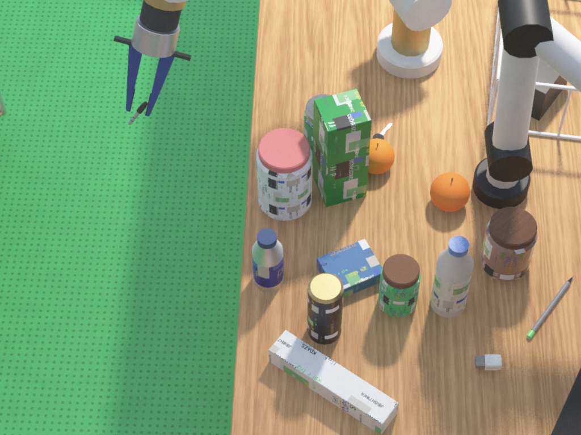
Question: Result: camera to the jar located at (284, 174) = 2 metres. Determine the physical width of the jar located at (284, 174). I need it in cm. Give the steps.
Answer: Depth = 200.0 cm (given)
Opposite edges: (257, 174), (311, 174)
Span in pixels = 311 - 257 = 54 px
Focal length ≈ 1260 px
True span = depth * span in pixels / focal length = 200.0 * 54 / 1260 = 8.6 cm
